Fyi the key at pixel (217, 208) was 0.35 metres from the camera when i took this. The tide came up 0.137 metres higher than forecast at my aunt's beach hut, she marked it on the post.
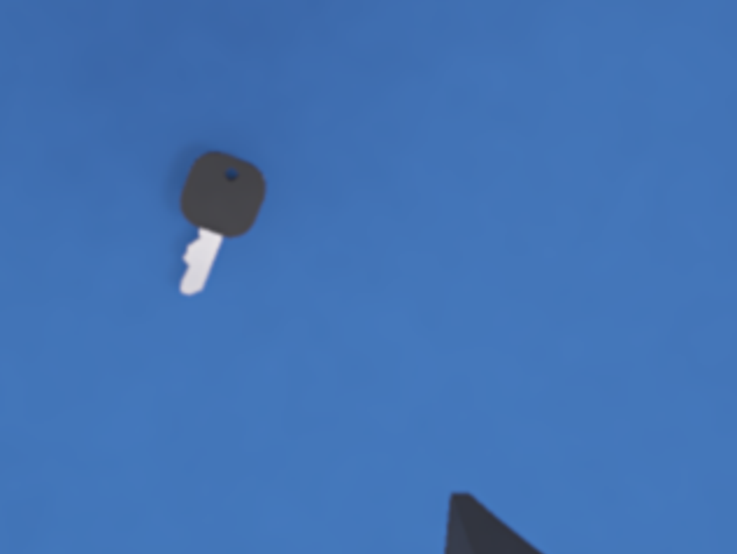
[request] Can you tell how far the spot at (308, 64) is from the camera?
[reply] 0.341 metres
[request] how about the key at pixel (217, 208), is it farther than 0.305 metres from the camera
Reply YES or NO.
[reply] YES
